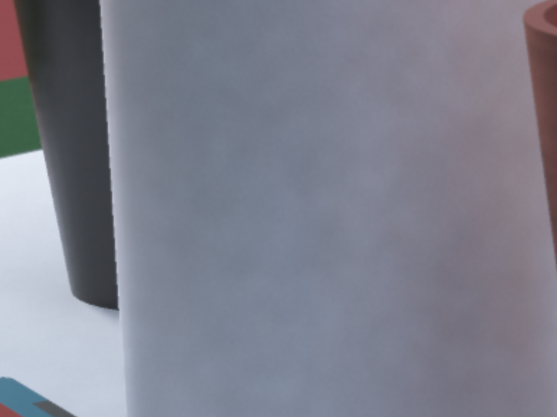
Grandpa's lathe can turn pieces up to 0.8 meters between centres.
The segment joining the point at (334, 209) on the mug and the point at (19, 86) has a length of 5.355 meters.
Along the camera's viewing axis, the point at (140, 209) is 0.514 meters out.
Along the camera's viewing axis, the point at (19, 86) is 5.819 meters out.
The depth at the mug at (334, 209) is 0.494 meters.
